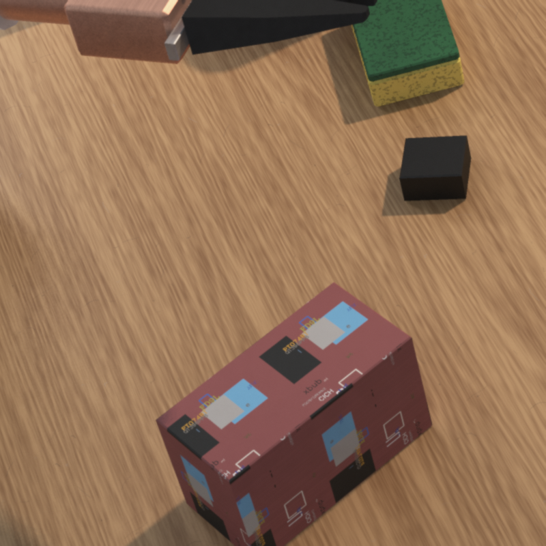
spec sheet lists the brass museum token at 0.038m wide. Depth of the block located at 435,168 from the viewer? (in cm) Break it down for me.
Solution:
Physical size ≈ 4.1 cm
Endpoints: (401, 169), (470, 166)
Size in pixels = √((470 − 401)² + (169 − 166)²) = 69 px
Focal length ≈ 2200 px
Depth = focal length × physical size / size in pixels = 2200 × 4.1 / 69 = 130.7 cm
